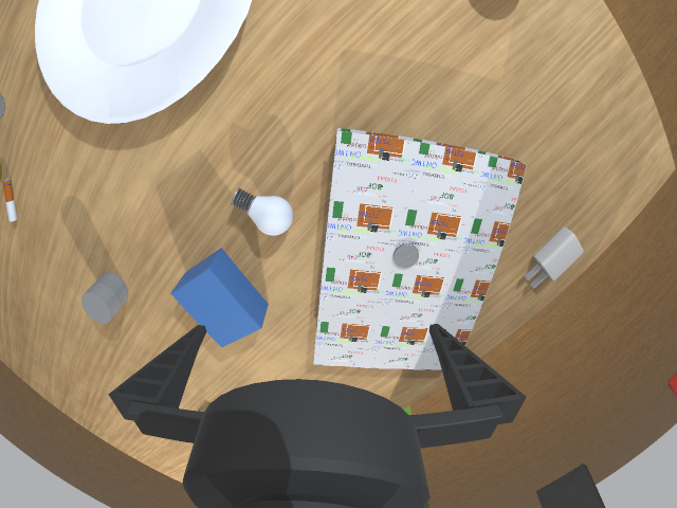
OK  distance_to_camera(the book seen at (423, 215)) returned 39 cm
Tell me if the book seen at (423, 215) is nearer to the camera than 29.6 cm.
No
